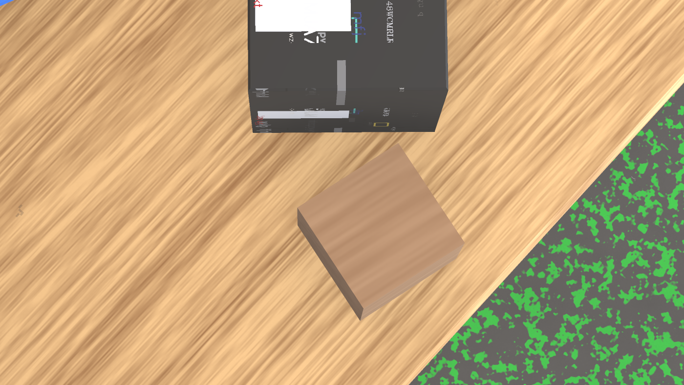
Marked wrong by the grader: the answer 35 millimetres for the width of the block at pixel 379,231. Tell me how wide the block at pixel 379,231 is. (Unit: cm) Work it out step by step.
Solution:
Distance ≈ 73.3 cm
Edges: (325, 266), (433, 195)
Size in the image = sqrt((433 - 325)^2 + (266 - 195)^2) = 129 px
Focal length ≈ 2130 px
Actual size = distance * size in the image / focal length = 73.3 * 129 / 2130 = 4.4 cm
